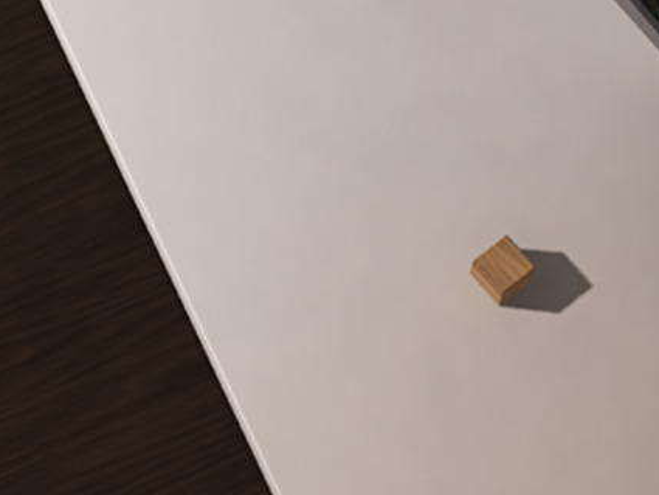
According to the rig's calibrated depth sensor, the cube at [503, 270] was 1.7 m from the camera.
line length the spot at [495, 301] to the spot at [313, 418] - 0.13 m
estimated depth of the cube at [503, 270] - 1.7 m
